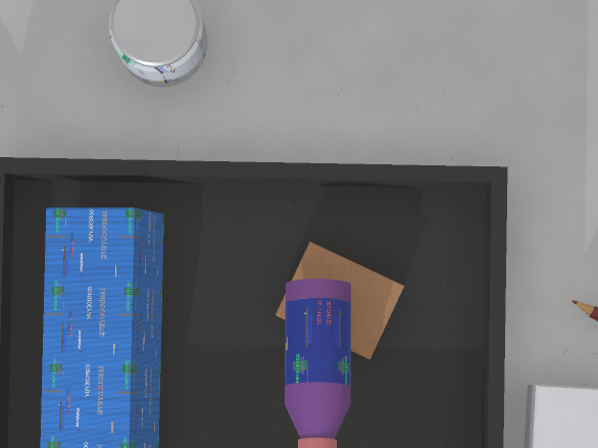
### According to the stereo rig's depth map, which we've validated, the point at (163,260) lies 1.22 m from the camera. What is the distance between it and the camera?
1.22 m.

